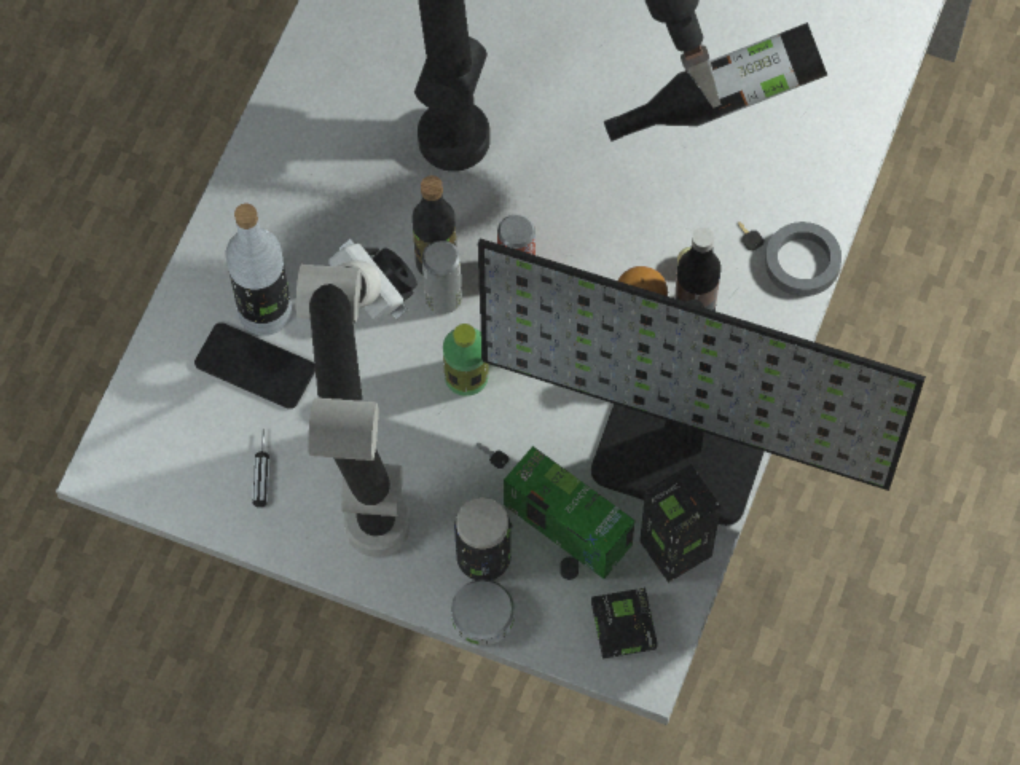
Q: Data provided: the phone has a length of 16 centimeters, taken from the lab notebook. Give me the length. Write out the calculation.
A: Real span ≈ 16.0 cm (given)
There's nothing to calculate: the length is 16.0 cm.
